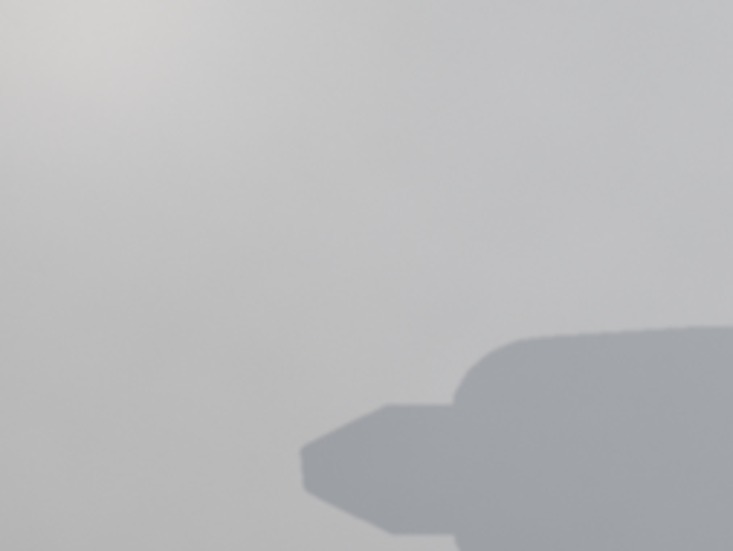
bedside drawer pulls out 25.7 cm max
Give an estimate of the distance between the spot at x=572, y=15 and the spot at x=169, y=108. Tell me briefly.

That's roughly 6.3 cm.

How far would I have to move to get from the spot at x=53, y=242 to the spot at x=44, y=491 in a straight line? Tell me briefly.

Just about 5.1 cm.

